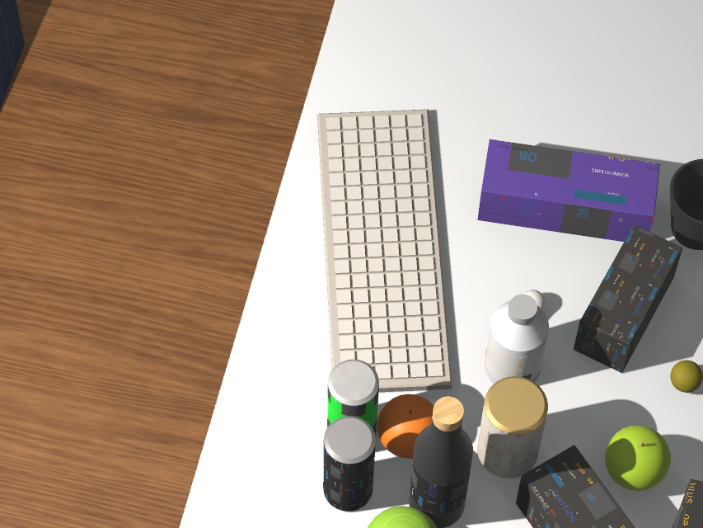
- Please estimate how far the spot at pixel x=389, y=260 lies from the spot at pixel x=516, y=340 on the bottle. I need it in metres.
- About 0.22 meters.
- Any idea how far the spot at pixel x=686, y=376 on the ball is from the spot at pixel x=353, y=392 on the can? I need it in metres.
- About 0.38 meters.
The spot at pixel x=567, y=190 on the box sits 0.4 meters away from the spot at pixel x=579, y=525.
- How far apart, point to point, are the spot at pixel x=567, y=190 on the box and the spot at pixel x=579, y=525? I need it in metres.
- 0.4 meters.
